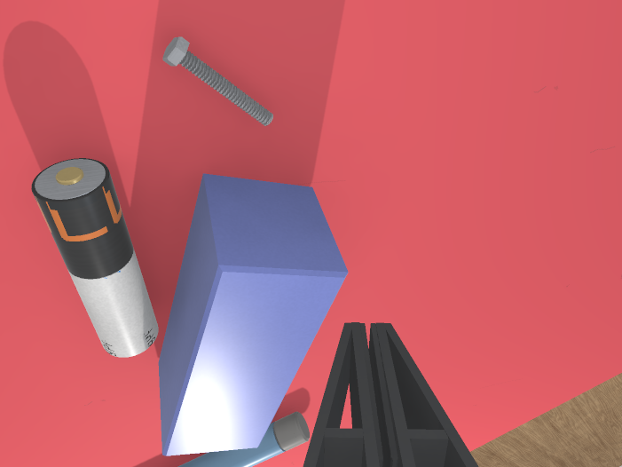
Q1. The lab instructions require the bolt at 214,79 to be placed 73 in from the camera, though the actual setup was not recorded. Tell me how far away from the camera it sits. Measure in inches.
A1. 4.8 in

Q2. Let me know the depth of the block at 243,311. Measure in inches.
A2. 5.1 in

